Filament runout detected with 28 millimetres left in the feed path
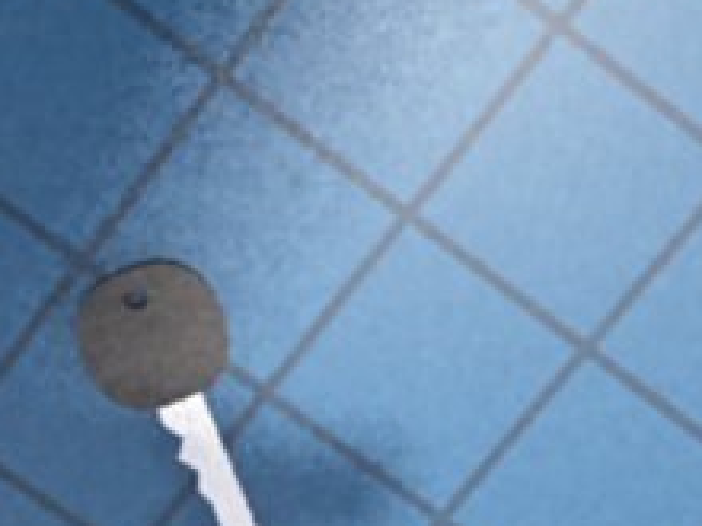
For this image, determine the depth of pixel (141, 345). 208 millimetres.
